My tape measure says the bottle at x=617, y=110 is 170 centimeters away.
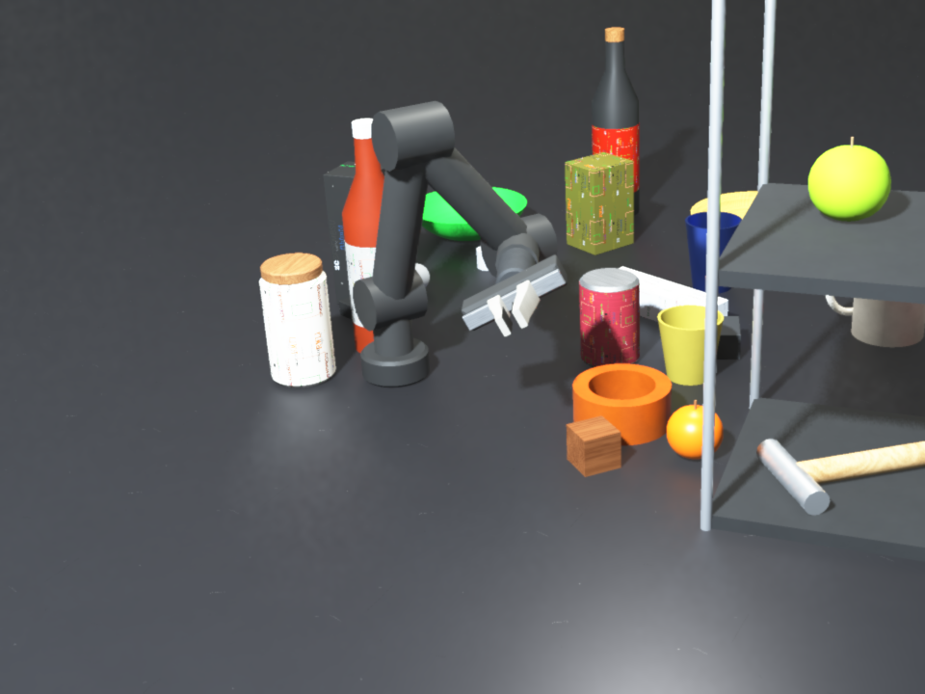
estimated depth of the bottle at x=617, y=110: 170 centimeters
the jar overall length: 14 centimeters
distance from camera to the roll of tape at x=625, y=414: 117 centimeters
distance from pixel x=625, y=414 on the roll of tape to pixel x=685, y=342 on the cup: 13 centimeters
